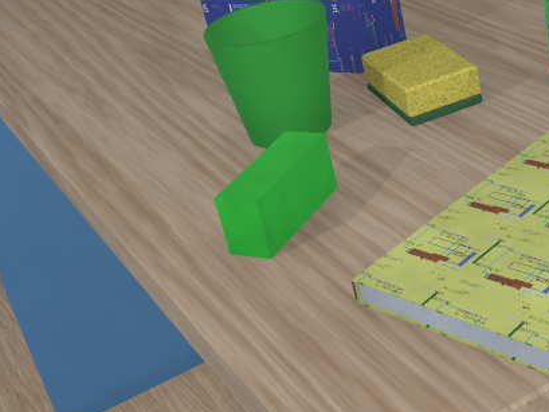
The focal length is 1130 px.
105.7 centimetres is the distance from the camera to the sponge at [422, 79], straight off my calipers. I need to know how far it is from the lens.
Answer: 105.7 centimetres.
